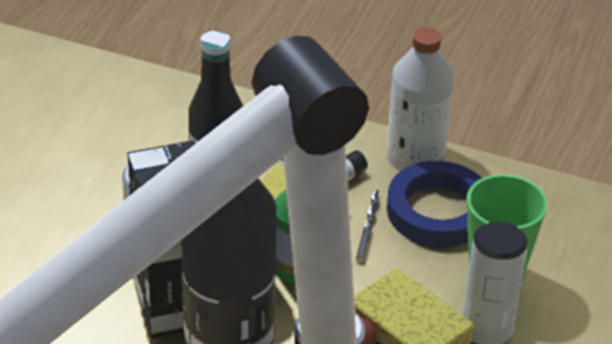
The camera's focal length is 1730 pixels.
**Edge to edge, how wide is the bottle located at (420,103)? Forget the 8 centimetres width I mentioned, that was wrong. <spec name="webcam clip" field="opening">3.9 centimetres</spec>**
~6 centimetres

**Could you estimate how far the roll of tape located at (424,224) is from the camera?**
~186 centimetres

